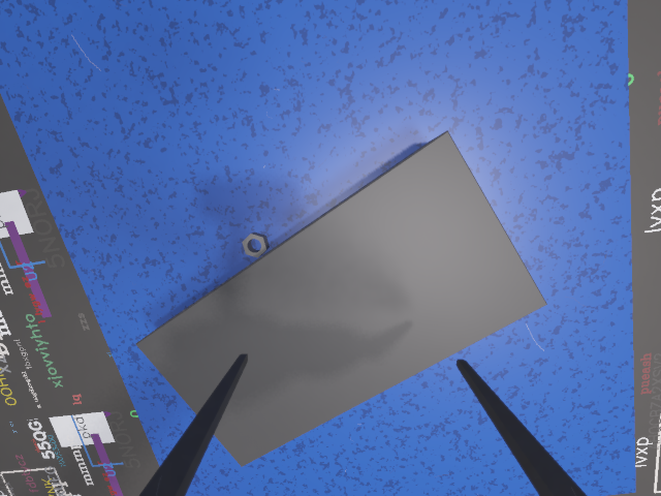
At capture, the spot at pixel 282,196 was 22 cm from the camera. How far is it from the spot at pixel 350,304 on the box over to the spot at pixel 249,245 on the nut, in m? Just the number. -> 0.098
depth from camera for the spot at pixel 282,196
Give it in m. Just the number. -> 0.22
